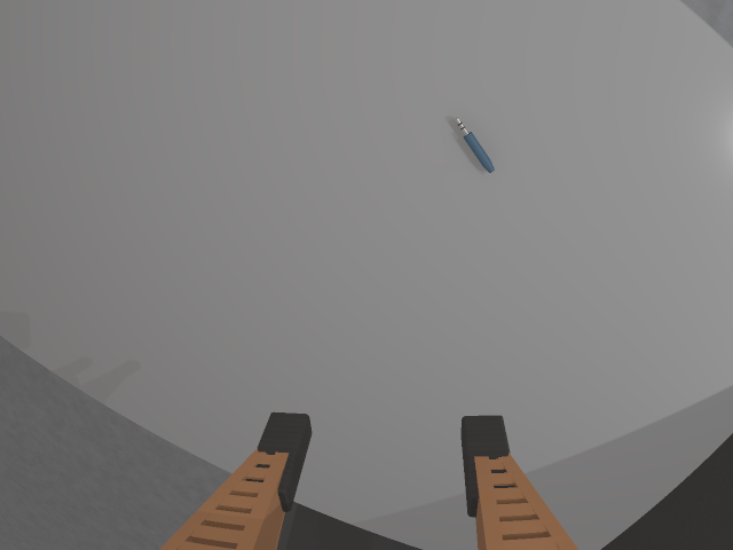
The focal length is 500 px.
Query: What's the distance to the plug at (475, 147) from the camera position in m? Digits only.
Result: 0.329
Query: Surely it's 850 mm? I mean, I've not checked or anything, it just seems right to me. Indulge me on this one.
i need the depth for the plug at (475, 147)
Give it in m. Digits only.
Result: 0.329
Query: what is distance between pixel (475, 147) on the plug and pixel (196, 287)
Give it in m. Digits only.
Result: 0.256
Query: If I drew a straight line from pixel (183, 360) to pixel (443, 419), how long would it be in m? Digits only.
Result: 0.251
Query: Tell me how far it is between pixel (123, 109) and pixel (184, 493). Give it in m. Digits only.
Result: 1.939
